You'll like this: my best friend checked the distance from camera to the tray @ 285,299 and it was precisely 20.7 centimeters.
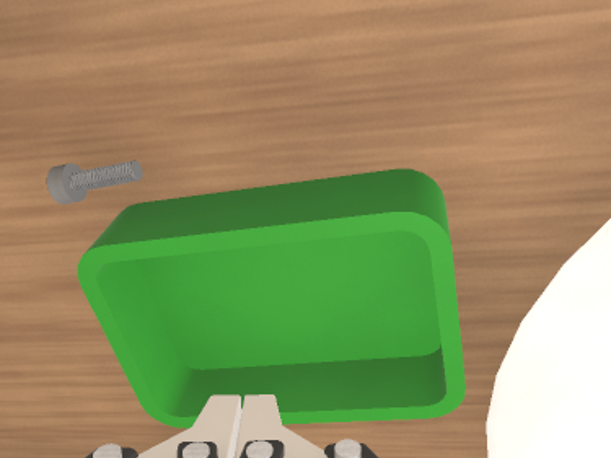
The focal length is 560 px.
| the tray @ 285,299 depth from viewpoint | 20.7 centimeters |
